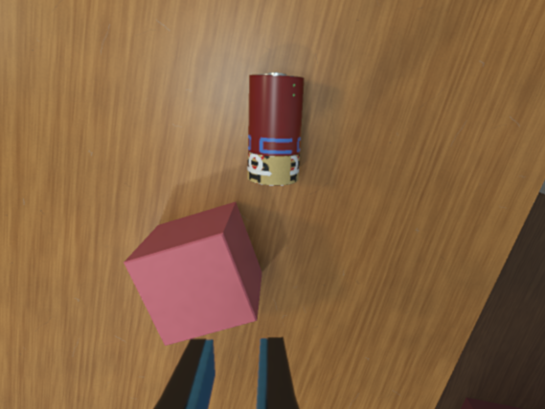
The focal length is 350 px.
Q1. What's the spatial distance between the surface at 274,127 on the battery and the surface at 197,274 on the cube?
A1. 0.074 metres.

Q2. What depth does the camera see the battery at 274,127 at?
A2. 0.159 metres.

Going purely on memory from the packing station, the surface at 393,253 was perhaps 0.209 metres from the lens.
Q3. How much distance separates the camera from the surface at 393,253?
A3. 0.205 metres.

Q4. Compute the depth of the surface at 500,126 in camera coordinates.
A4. 0.181 metres.

